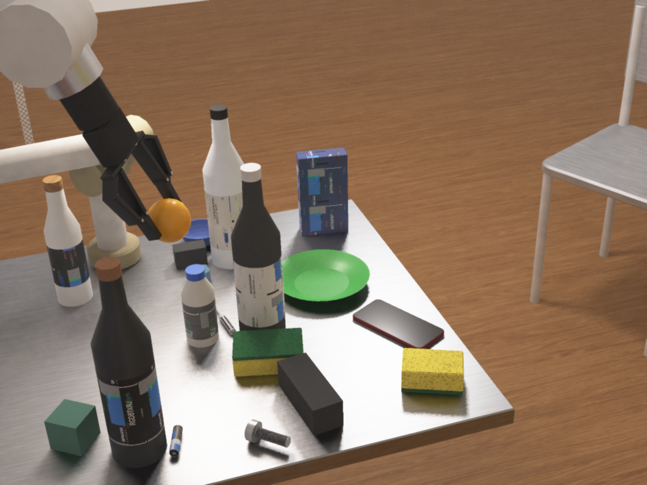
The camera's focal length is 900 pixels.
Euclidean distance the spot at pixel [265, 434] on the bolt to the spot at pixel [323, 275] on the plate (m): 0.4
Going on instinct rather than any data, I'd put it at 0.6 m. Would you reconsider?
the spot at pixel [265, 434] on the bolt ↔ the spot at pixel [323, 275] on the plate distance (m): 0.4
